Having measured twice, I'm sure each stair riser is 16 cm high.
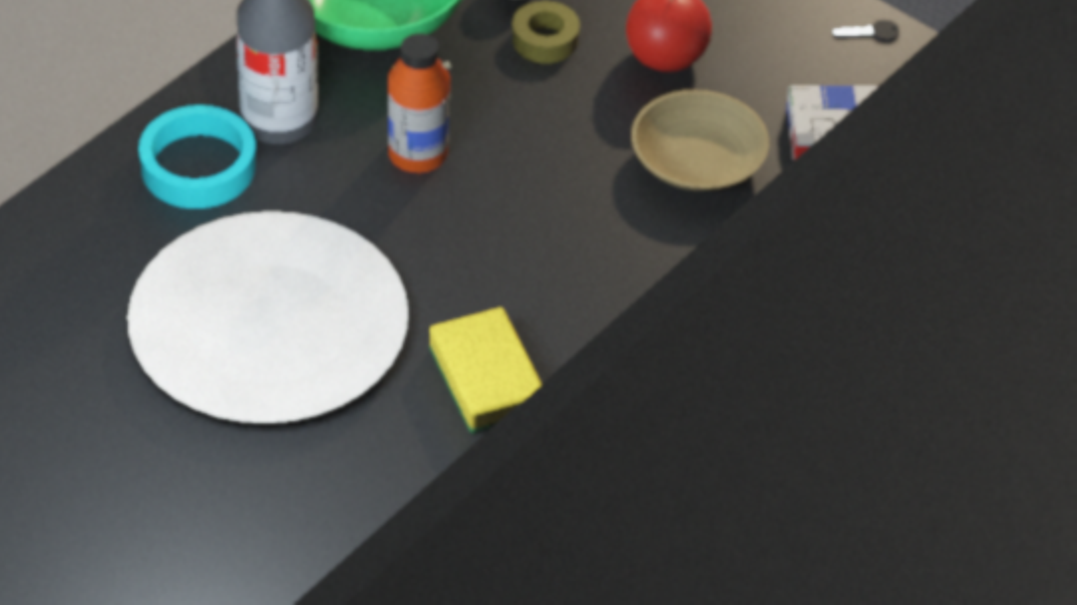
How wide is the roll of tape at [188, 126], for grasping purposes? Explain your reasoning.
Depth ≈ 242.5 cm
Edge pixels: (140, 156), (254, 156)
Span in pixels = 254 − 140 = 114 px
Focal length ≈ 2960 px
True span = depth × span in pixels / focal length = 242.5 × 114 / 2960 = 9.3 cm
